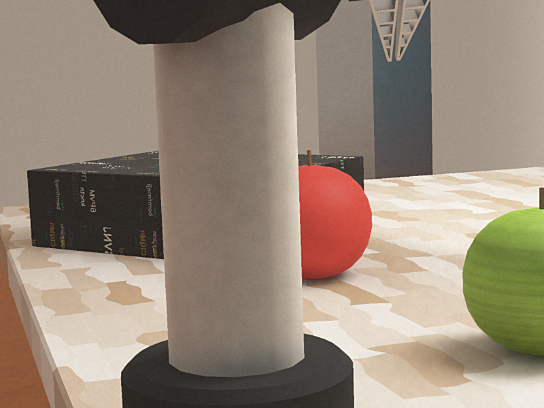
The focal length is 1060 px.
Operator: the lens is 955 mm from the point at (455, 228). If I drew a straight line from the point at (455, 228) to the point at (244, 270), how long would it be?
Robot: ~577 mm
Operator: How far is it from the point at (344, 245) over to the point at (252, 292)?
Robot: ~330 mm
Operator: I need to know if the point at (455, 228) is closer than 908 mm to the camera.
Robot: no
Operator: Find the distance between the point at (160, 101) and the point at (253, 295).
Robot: ~84 mm
